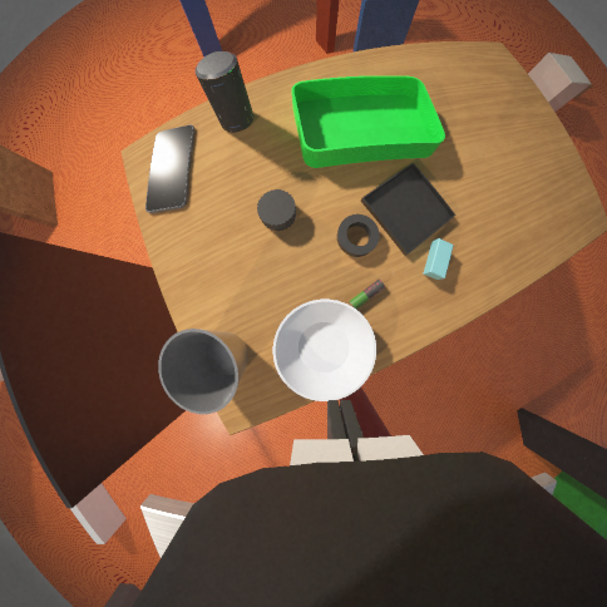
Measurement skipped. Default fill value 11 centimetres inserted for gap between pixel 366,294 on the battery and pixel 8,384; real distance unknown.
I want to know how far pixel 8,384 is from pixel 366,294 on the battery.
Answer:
Somewhere around 59.5 centimetres.
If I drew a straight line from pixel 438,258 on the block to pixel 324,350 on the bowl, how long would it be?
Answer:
19.4 centimetres
